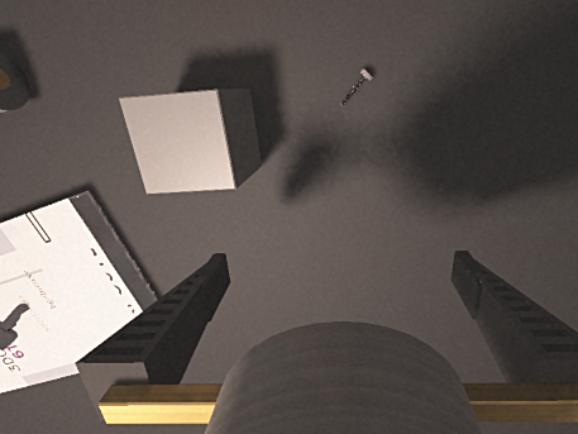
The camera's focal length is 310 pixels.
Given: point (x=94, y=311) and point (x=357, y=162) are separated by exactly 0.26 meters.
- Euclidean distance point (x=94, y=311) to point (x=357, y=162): 0.26 meters.
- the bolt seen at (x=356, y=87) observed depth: 0.195 meters.
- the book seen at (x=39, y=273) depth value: 0.294 meters.
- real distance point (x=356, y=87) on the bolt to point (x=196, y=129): 0.104 meters.
